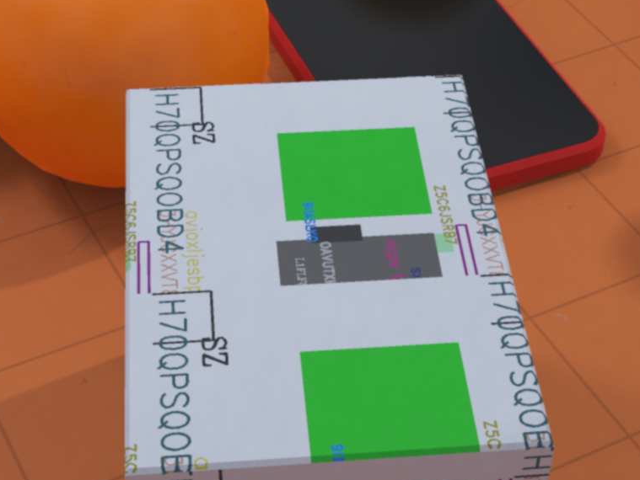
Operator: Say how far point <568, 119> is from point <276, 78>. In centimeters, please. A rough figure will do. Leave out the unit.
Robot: 9
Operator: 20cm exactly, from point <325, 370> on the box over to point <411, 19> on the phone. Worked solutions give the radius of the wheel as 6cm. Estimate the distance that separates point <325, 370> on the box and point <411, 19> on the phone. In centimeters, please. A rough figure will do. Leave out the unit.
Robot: 20
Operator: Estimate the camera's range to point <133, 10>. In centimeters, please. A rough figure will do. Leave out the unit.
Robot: 34
